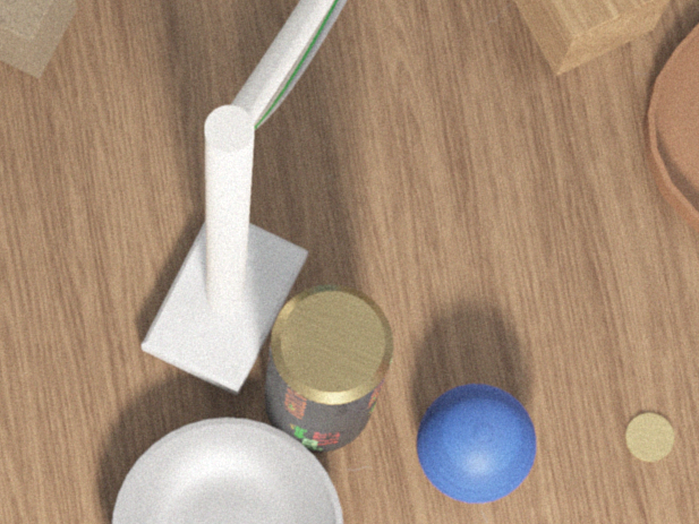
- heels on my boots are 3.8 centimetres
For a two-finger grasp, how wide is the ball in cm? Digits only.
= 5.5
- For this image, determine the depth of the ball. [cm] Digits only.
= 102.7
